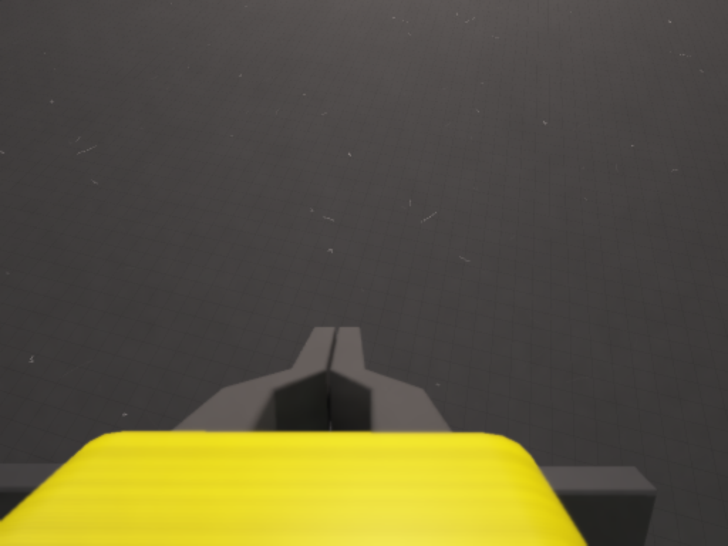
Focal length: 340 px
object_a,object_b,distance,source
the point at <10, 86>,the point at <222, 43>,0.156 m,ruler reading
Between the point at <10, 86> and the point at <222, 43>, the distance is 0.156 m.
